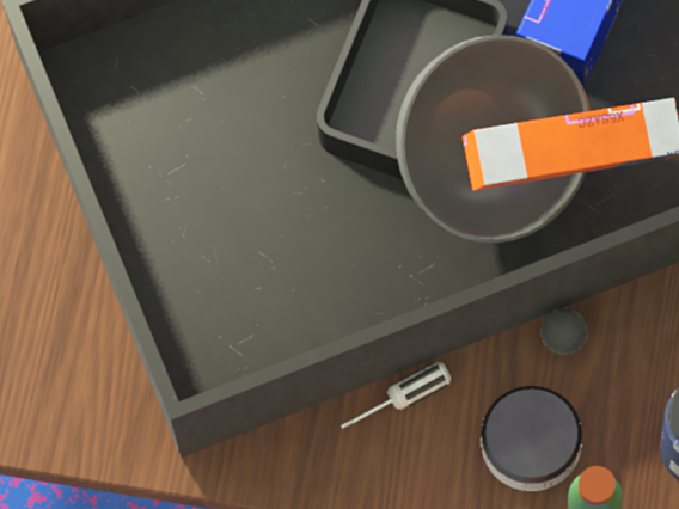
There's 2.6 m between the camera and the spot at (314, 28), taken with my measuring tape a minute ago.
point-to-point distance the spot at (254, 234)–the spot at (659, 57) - 0.3 m
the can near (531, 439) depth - 2.5 m
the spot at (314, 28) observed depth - 2.6 m
